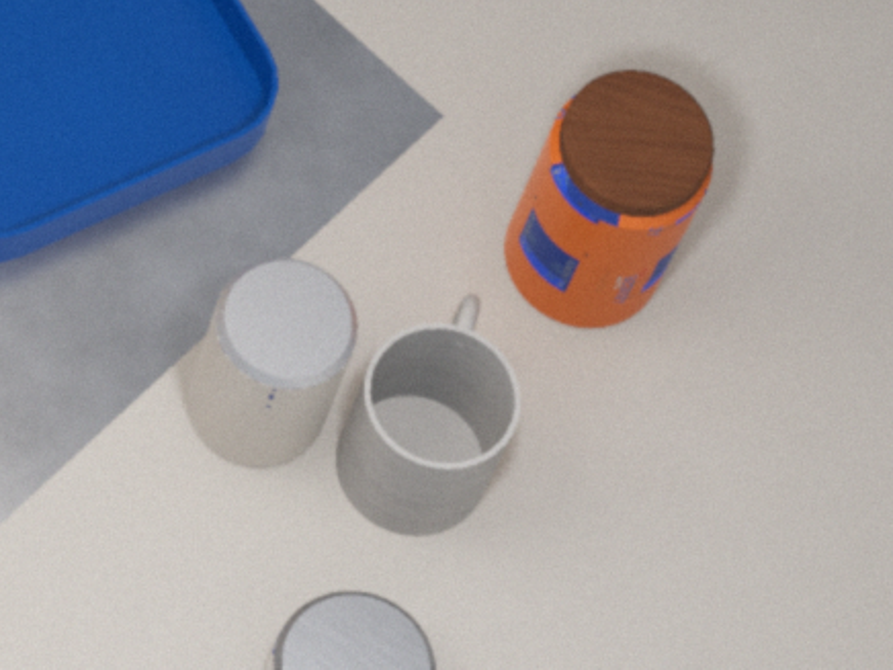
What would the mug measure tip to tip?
around 0.12 meters

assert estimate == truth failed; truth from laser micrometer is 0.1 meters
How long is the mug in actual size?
It's 0.1 meters long.

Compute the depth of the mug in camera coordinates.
The camera is 2.39 meters from the mug.

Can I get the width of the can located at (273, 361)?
0.06 meters

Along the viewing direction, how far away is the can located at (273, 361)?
That's 2.28 meters.

